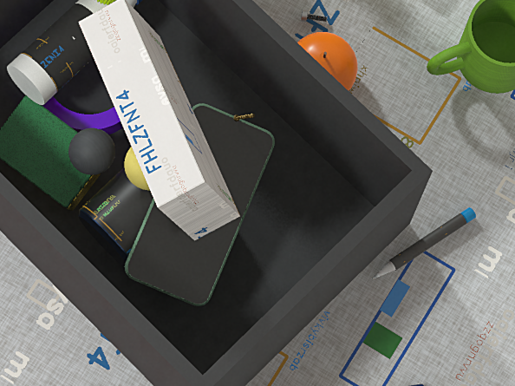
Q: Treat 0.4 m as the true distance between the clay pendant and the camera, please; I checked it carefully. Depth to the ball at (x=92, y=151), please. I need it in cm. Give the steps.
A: Actual span ≈ 3.9 cm
Edge pixels: (68, 151), (114, 151)
Span in the image = 114 - 68 = 46 px
Focal length ≈ 2190 px
Depth = focal length · actual span / span in the image = 2190 · 3.9 / 46 = 185.7 cm
